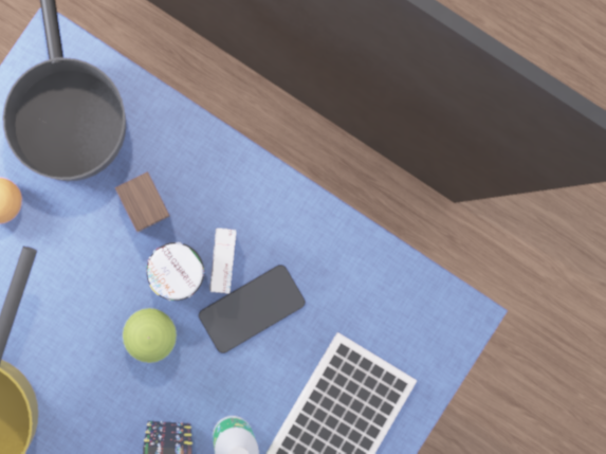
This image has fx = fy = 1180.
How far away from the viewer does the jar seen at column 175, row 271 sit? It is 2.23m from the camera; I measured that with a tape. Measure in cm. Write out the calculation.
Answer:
Distance = 223.0 cm (from the question)
There's nothing to calculate: the depth is 223.0 cm.
